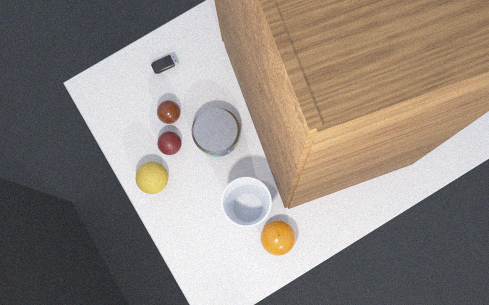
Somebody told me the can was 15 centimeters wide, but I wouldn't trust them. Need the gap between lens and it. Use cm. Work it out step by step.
Real size ≈ 8.4 cm
Opposite edges: (194, 141), (238, 122)
Size in the image = √((238 − 194)² + (141 − 122)²) = 48 px
Focal length ≈ 600 px
Depth = focal length × real size / size in the image = 600 × 8.4 / 48 = 105.0 cm
